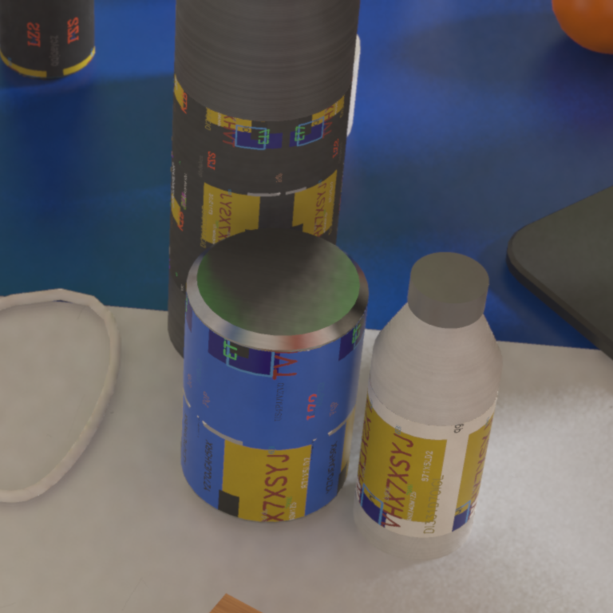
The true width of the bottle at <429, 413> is 5 cm.
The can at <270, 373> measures 7.2 cm across.
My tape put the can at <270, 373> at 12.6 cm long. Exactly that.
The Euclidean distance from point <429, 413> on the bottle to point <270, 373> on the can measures 6.4 cm.
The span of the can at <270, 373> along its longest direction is 12.6 cm.
